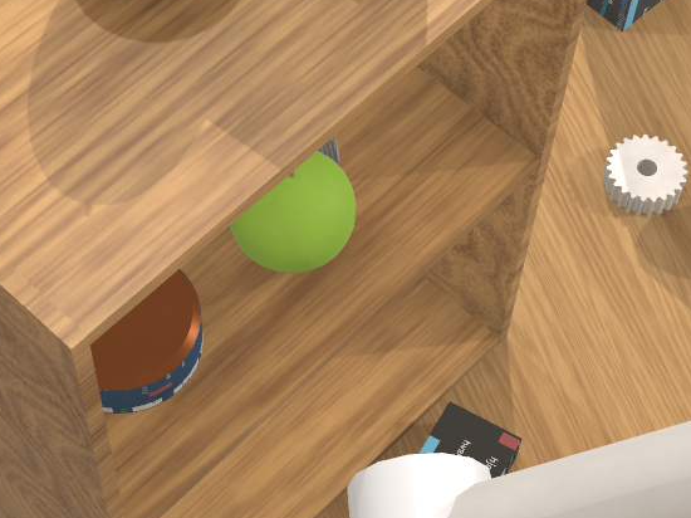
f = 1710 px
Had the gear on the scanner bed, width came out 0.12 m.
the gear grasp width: 0.12 m.
